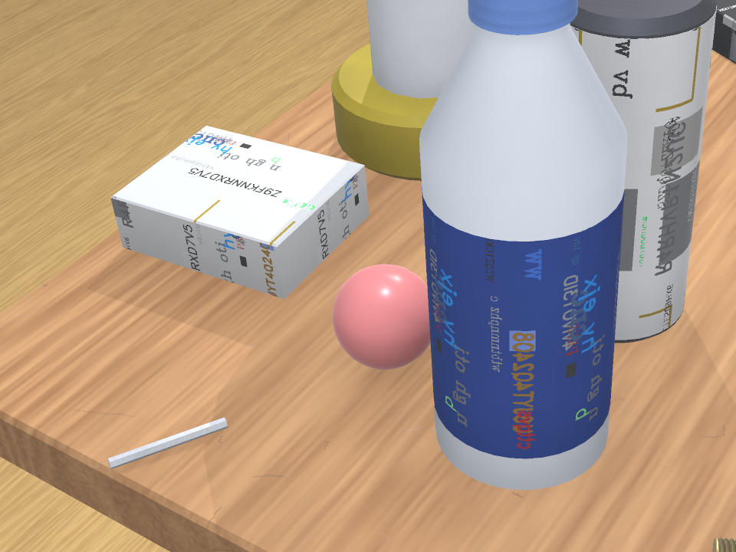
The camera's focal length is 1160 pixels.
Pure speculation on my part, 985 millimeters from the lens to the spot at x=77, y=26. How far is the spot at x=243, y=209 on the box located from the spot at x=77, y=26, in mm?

approx 2269 millimeters

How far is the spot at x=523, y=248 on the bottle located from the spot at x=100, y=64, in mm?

They're about 2244 millimeters apart.

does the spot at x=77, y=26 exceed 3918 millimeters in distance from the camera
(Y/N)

N

